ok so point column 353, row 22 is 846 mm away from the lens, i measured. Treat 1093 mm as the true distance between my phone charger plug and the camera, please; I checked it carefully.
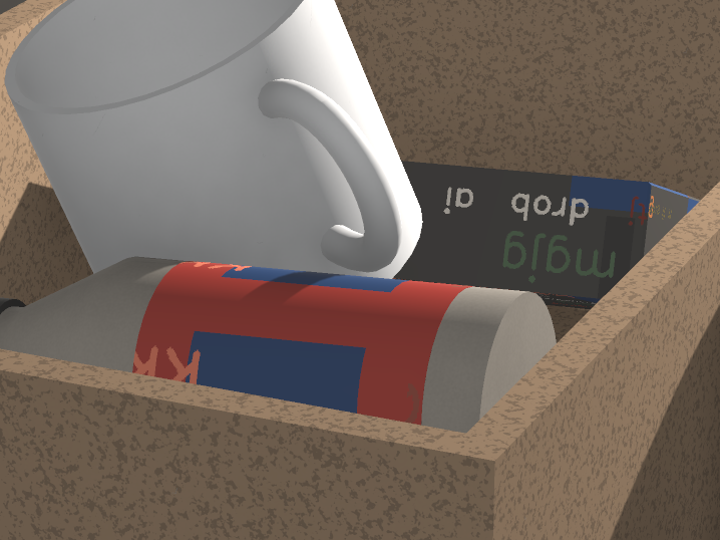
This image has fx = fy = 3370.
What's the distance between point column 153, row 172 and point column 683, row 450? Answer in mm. 116 mm
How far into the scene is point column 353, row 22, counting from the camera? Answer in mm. 846 mm
